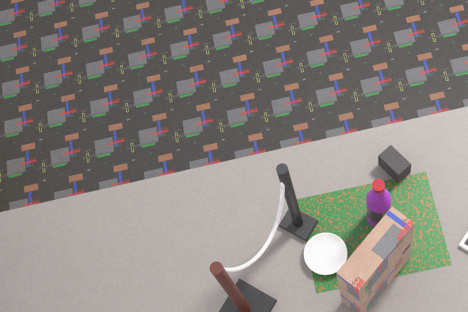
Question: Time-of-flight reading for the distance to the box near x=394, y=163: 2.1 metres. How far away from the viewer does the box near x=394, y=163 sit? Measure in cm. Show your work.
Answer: Distance from the camera ≈ 210.0 cm (from the question)
Answer: 210.0 cm
